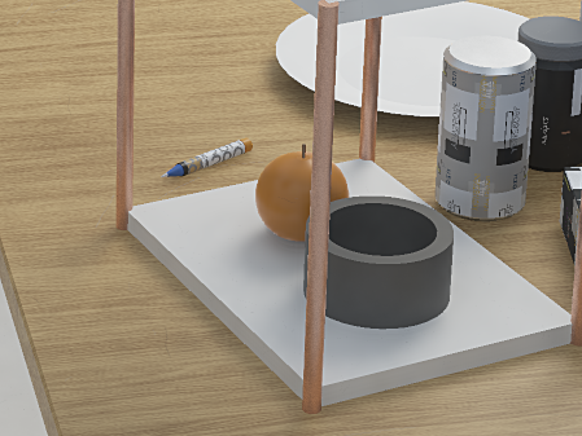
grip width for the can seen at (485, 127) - 0.07 m
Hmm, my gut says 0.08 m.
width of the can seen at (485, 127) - 0.07 m
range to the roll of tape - 1.61 m
